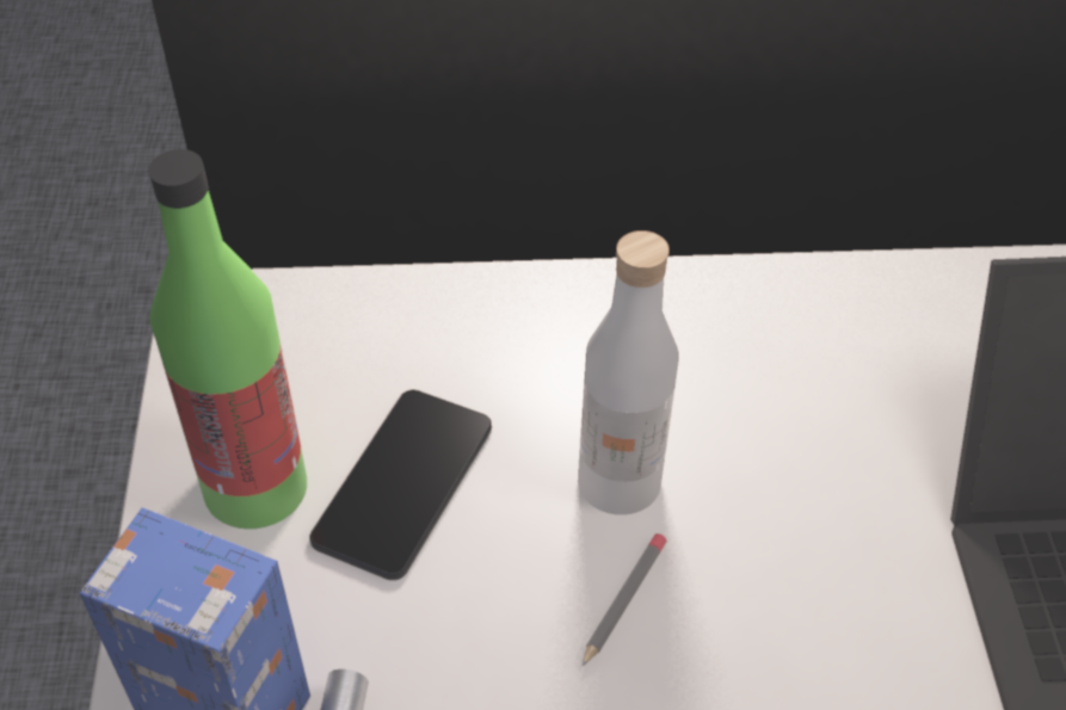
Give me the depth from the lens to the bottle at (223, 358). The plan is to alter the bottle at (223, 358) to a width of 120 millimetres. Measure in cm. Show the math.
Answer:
Physical size: about 7.3 cm
Edges: (158, 351), (276, 326)
Size in pixels = sqrt((276 - 158)^2 + (351 - 326)^2) = 121 px
Focal length: about 1390 px
Distance = focal length * physical size / size in pixels = 1390 * 7.3 / 121 = 83.9 cm
